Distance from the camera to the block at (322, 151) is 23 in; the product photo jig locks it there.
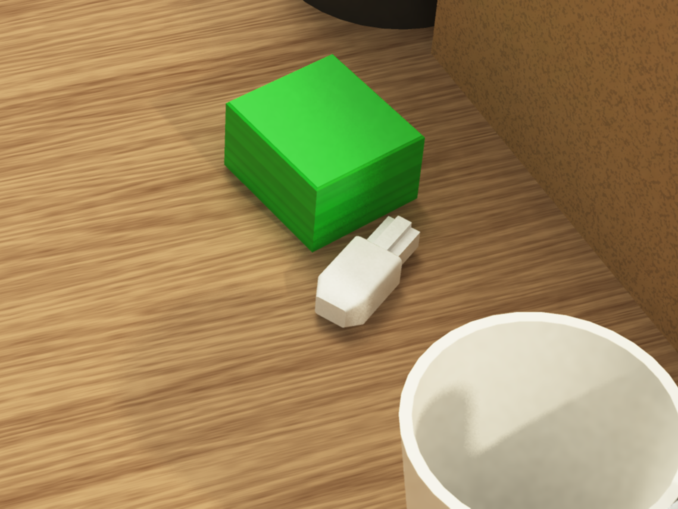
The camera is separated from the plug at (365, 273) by 22.5 in.
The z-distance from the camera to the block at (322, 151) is 23 in.
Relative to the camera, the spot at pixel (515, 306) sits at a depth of 23 in.
